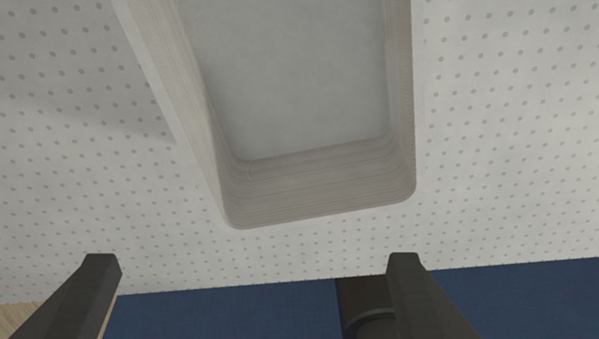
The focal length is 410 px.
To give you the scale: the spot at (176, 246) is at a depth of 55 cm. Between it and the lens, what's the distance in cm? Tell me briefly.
The depth at the spot at (176, 246) is 55 centimeters.

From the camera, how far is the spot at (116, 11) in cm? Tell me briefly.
The depth of the spot at (116, 11) is 25.4 centimeters.

